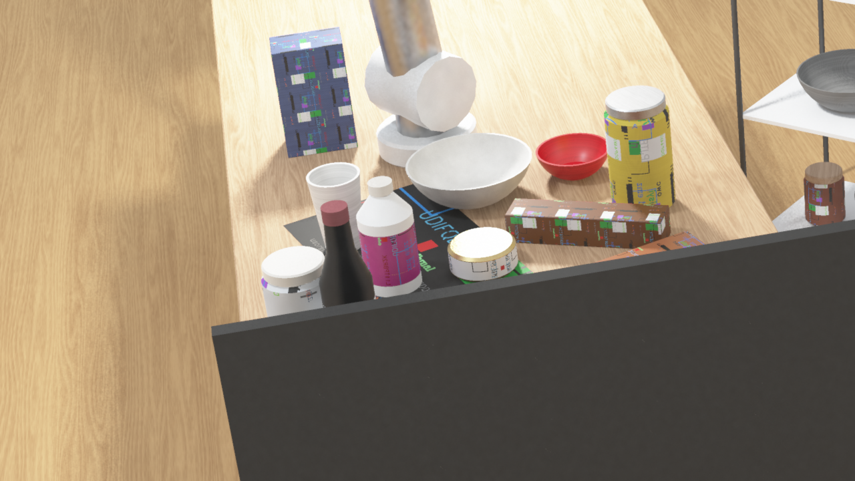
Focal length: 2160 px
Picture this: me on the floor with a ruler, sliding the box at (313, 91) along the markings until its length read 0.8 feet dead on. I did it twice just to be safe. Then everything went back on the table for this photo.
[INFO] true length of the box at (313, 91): 0.8 feet
